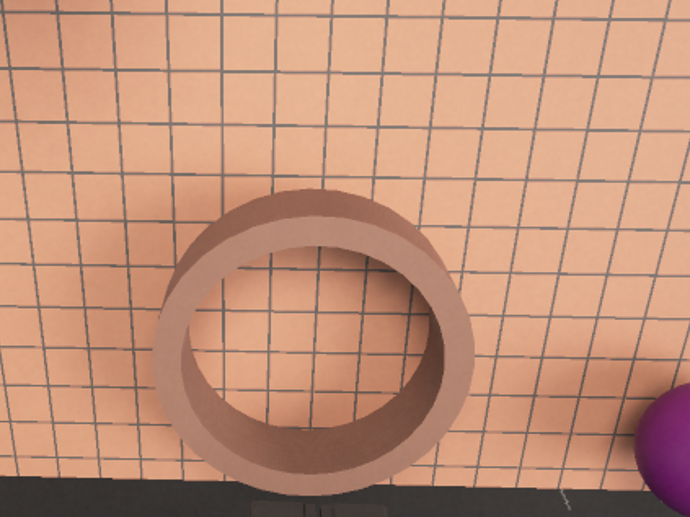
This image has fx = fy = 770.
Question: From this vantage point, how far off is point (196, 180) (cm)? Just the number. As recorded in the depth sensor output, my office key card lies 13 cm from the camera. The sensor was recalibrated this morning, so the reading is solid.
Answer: 22.3

